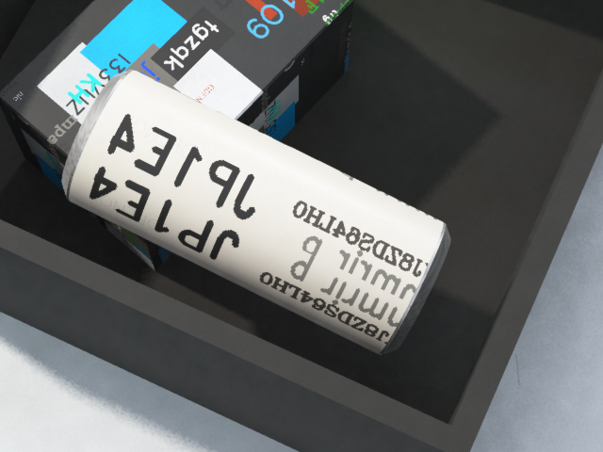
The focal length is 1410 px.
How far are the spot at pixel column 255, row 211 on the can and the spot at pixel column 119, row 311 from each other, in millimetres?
~58 mm
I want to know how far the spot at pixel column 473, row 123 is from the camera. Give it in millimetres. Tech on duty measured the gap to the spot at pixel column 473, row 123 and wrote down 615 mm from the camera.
615 mm
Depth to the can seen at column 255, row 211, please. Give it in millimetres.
~485 mm
